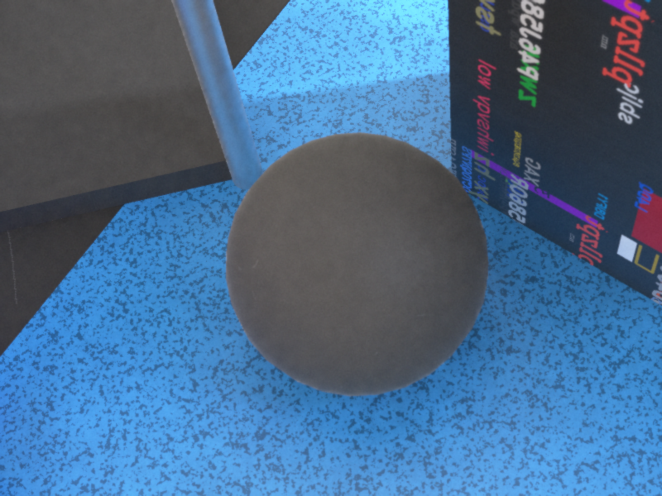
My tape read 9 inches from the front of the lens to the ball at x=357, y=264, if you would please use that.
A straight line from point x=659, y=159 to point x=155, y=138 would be 5.1 inches long.
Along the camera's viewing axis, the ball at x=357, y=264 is 9 inches out.
